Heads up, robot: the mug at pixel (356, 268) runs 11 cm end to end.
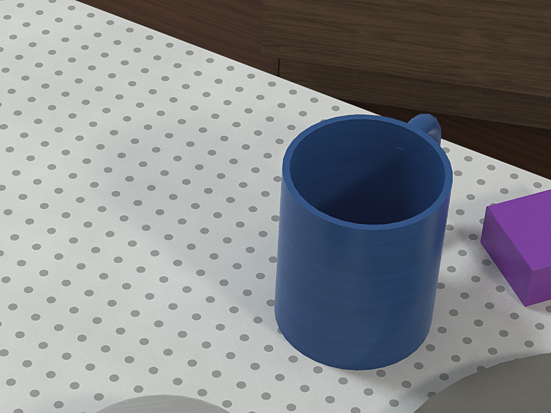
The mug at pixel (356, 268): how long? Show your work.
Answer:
Actual span: about 11.0 cm (from the question)
So the length is 11.0 cm.
